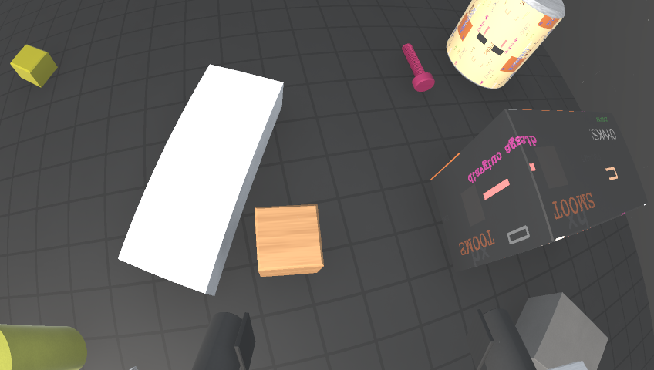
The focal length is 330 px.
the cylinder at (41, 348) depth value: 11.6 cm
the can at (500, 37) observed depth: 23.2 cm
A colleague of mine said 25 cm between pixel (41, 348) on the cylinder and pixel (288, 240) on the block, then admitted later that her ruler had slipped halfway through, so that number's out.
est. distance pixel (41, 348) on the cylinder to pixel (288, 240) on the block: 15.5 cm
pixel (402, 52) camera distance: 29.1 cm
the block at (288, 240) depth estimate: 17.6 cm
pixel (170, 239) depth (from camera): 17.2 cm
